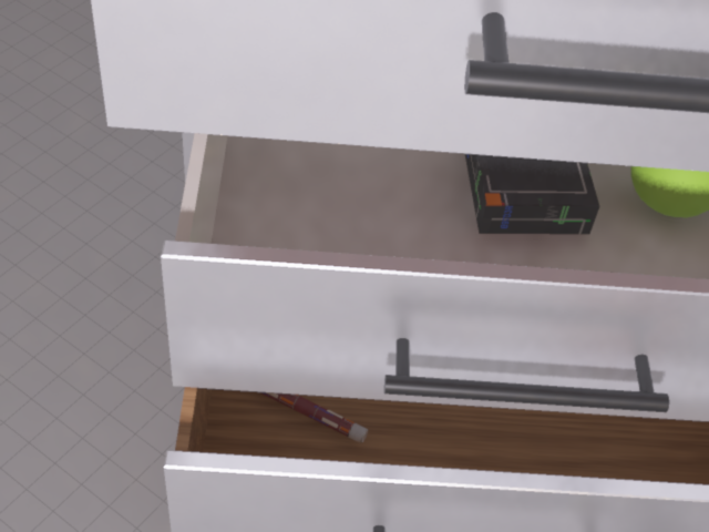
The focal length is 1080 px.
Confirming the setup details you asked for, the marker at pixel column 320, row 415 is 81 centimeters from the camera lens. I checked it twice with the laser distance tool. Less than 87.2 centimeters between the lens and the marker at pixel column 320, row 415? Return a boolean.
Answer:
True
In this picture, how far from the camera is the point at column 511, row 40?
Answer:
37.1 centimeters
